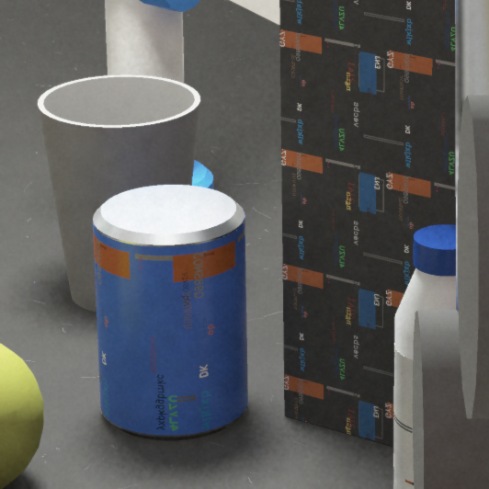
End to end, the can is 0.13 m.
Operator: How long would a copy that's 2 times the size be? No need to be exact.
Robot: 0.26 m
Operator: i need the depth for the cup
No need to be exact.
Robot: 1.3 m
